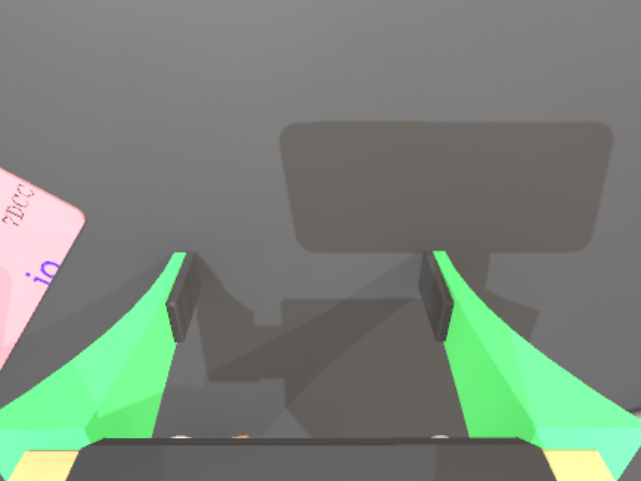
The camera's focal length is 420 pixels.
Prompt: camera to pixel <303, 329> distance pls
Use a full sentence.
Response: The z-distance from the camera to pixel <303, 329> is 13.3 cm.

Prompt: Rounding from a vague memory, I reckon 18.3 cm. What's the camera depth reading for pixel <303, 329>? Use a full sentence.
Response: Relative to the camera, pixel <303, 329> sits at a depth of 13.3 cm.

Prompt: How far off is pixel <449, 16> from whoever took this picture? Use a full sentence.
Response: Pixel <449, 16> sits 8.3 cm from the camera.

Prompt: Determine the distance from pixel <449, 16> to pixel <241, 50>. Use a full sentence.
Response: The distance from pixel <449, 16> to pixel <241, 50> is 4.4 cm.

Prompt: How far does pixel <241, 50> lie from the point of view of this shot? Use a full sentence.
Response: Along the camera's viewing axis, pixel <241, 50> is 8.5 cm out.

